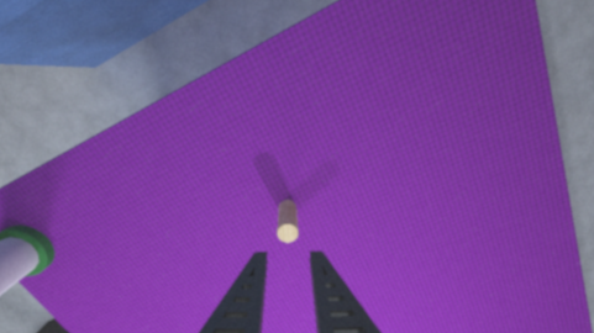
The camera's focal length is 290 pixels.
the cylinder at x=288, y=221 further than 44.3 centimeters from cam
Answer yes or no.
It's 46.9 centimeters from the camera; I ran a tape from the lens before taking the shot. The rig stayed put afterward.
Yes

